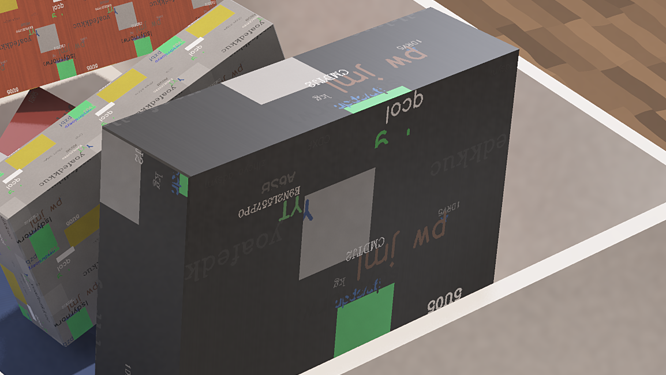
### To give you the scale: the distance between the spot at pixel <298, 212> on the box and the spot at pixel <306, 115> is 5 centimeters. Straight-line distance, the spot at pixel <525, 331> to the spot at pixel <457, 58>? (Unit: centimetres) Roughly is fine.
Approx. 15 centimeters

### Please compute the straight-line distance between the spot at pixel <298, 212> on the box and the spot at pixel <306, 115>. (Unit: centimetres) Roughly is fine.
5 centimeters

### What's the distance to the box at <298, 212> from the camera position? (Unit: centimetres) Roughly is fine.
Approx. 137 centimeters

